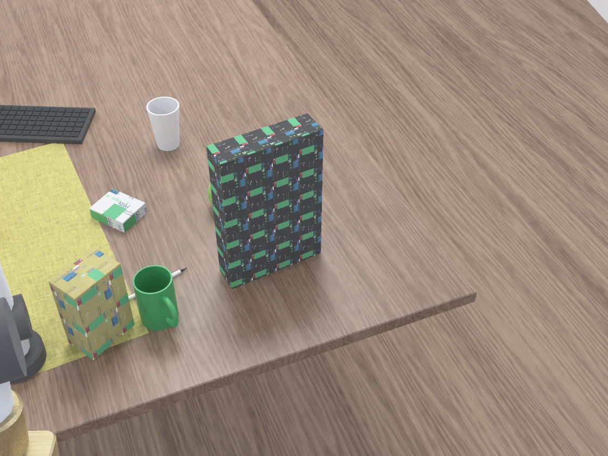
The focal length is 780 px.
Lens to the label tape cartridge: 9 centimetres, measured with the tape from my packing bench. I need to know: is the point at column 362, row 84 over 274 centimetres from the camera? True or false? true
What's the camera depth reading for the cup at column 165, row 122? about 172 centimetres
